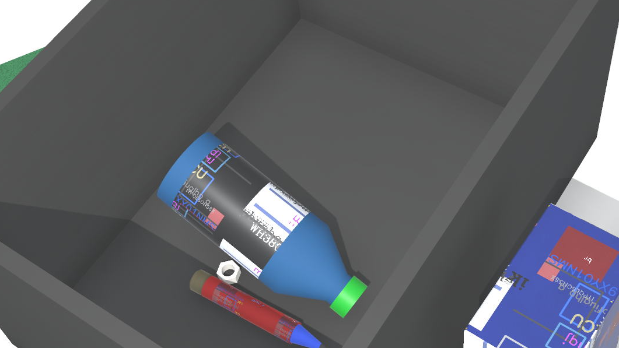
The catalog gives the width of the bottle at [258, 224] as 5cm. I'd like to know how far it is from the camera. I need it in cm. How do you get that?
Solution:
Physical size = 5.0 cm (as stated)
Endpoints: (240, 263), (293, 198)
Apparent size = √((293 − 240)² + (263 − 198)²) = 84 px
Focal length ≈ 1050 px
Depth = focal length × physical size ÷ apparent size = 1050 × 5.0 ÷ 84 = 62.5 cm
